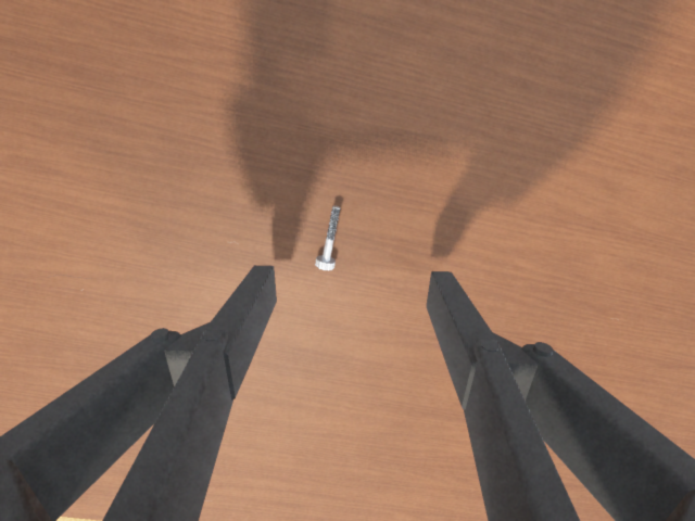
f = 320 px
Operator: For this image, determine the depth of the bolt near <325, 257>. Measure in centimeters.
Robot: The bolt near <325, 257> sits about 15.3 centimeters away.
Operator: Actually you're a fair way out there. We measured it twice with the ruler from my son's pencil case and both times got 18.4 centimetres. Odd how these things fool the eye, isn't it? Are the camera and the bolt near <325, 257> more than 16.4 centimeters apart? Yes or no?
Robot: yes
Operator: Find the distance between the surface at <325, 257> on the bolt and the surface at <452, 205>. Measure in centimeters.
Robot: 7.8 centimeters
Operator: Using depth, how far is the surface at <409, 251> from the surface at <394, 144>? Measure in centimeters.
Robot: It comes to 6.1 centimeters.
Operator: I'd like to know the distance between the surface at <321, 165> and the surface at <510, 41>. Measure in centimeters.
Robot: It comes to 10.5 centimeters.
